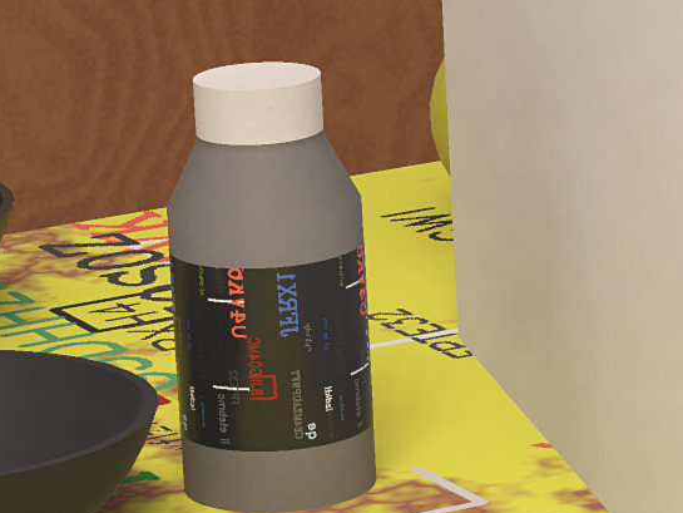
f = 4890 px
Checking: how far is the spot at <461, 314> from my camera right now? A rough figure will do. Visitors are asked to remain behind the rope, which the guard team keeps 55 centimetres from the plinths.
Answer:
Looks like 128 centimetres.
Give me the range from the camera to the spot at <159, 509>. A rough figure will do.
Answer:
Maybe 115 centimetres.
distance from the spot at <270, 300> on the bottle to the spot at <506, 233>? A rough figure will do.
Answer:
Just about 10 centimetres.
